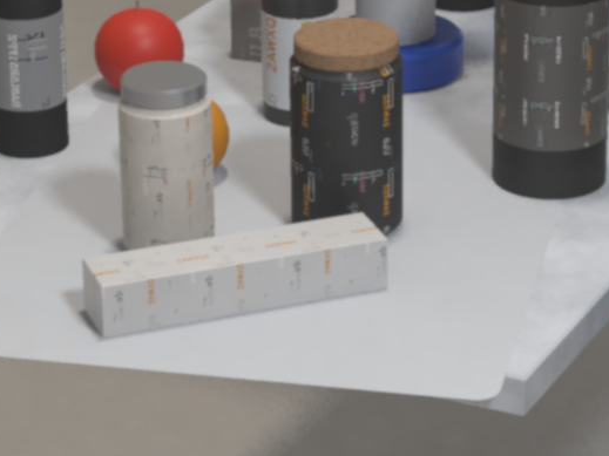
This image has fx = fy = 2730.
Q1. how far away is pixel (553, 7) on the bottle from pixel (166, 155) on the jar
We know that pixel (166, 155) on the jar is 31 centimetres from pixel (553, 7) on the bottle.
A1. 31 centimetres

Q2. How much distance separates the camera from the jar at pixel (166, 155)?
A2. around 193 centimetres

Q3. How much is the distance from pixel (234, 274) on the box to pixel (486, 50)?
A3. around 55 centimetres

